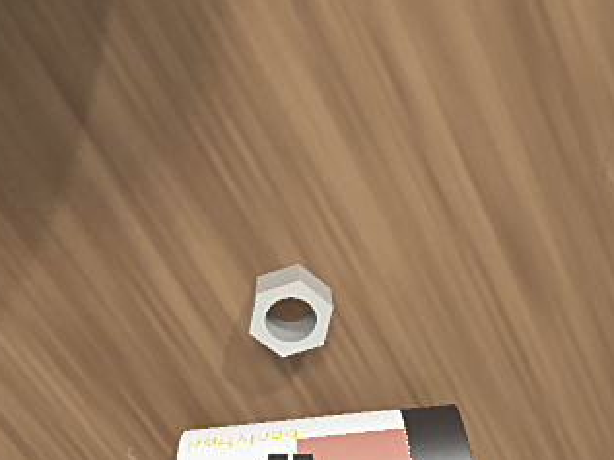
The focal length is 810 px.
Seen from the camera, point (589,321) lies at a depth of 18 centimetres.
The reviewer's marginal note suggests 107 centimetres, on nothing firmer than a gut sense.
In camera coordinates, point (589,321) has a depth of 18 centimetres.
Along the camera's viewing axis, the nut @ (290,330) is 17.3 centimetres out.
